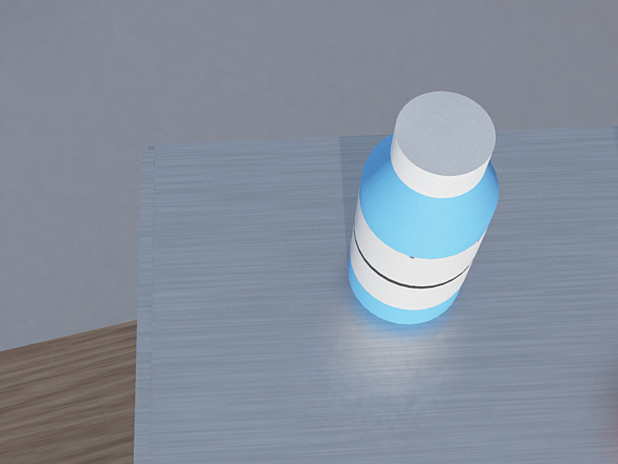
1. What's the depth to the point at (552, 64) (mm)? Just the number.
1780
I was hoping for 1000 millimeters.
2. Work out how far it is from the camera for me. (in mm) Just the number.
1780
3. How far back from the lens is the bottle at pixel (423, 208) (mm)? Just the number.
277
